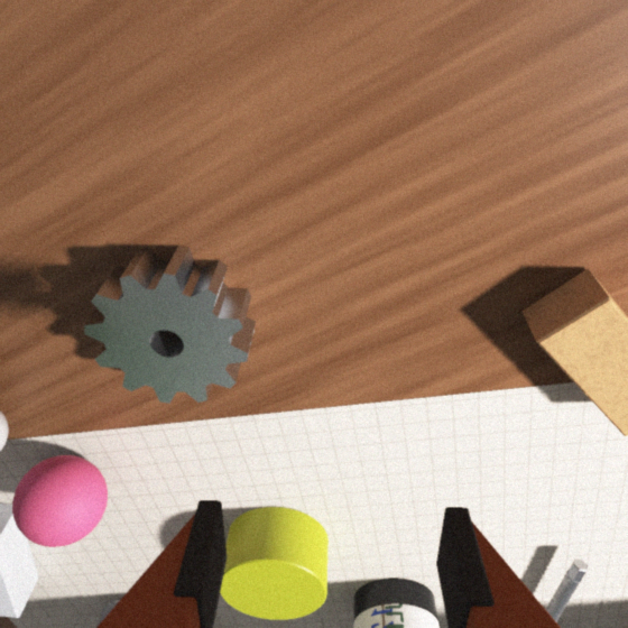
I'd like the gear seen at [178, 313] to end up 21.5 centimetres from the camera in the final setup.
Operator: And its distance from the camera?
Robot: Somewhere near 19.2 centimetres.
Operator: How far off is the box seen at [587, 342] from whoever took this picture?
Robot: Maybe 19 centimetres.
